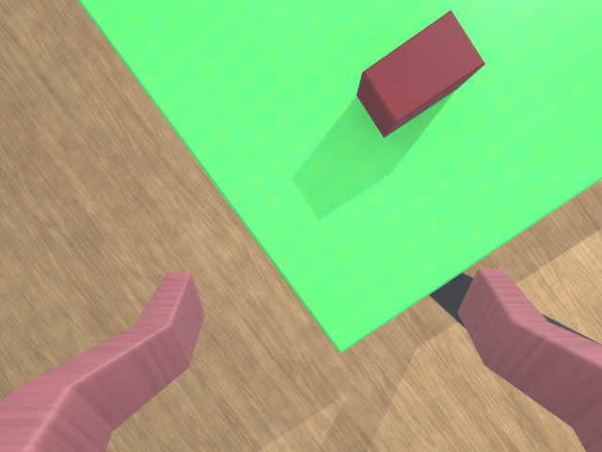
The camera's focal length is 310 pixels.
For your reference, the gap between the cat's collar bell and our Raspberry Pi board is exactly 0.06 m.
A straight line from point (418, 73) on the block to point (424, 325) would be 0.837 m long.
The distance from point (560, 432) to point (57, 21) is 1.8 m.
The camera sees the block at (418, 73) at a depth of 0.132 m.
